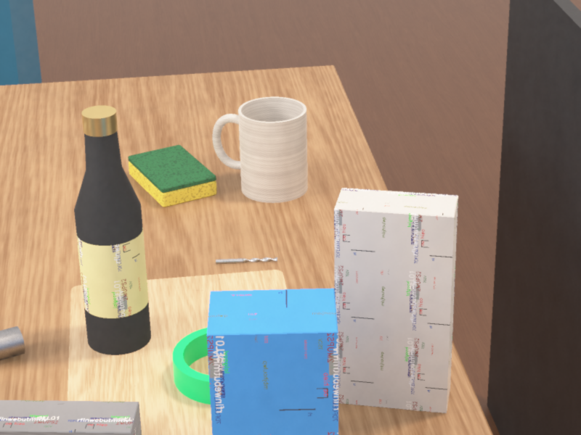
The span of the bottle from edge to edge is 0.059 m.
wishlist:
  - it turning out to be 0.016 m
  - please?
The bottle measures 0.059 m across.
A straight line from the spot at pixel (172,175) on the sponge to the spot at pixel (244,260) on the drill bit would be 0.188 m long.
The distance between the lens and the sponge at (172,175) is 1.536 m.
